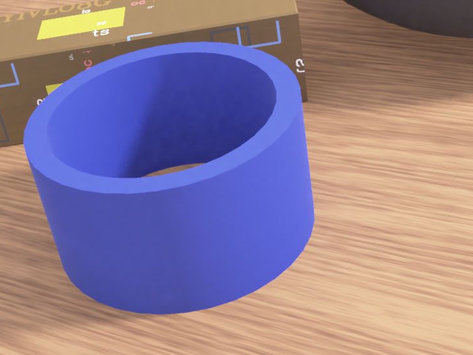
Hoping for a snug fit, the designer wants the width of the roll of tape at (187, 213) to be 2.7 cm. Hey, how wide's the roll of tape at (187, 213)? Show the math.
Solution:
Distance ~ 29.9 cm
Opposite edges: (43, 205), (307, 152)
Size in the image = sqrt((307 - 43)**2 + (205 - 152)**2) = 269 px
Focal length ~ 940 px
Actual size = distance * size in the image / focal length = 29.9 * 269 / 940 = 8.6 cm
